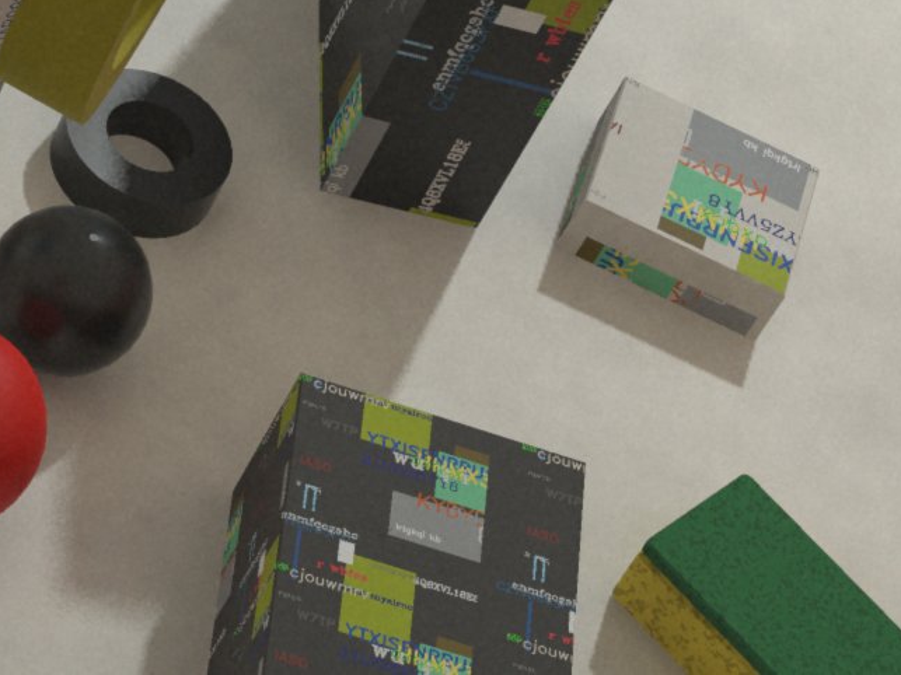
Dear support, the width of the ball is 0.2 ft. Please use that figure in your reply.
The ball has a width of 0.2 ft.
